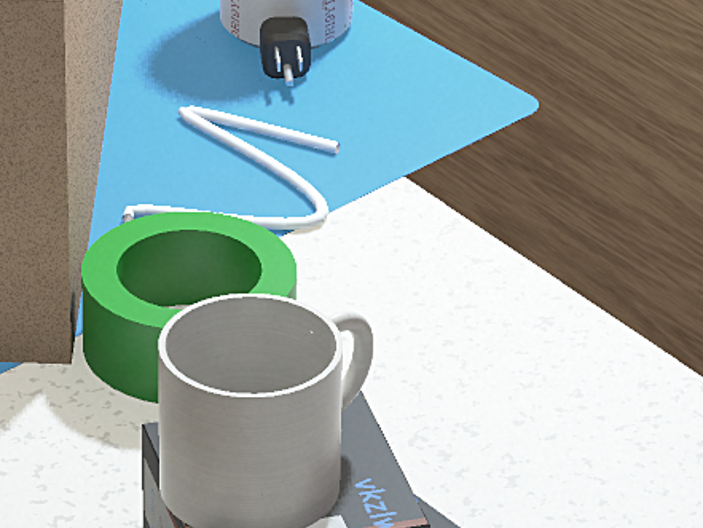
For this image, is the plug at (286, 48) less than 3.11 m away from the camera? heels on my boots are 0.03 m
yep
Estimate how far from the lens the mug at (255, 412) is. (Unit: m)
2.01 m
